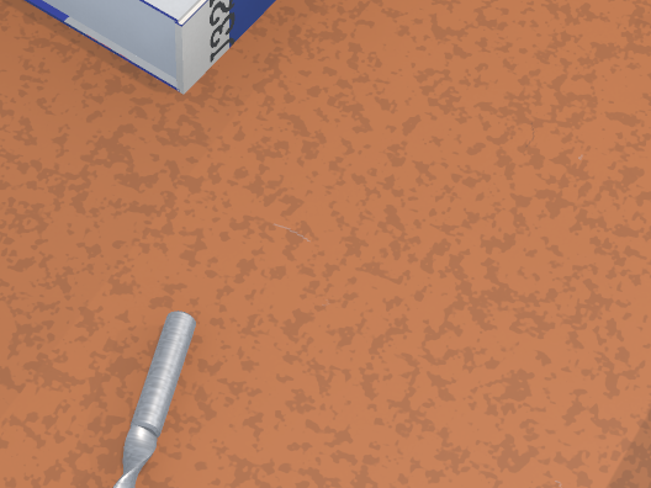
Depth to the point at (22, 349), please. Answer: approximately 43 cm
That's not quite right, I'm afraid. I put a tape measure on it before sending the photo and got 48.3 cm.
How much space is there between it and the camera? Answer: 48.3 cm
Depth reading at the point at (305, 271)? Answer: approximately 49.9 cm
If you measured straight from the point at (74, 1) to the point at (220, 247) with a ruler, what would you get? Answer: approximately 8.3 cm
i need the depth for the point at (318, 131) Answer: approximately 52.4 cm
